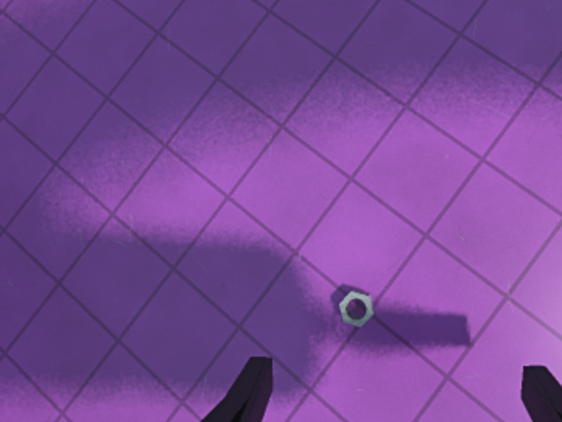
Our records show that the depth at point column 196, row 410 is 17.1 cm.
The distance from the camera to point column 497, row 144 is 13.8 cm.
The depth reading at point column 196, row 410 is 17.1 cm.
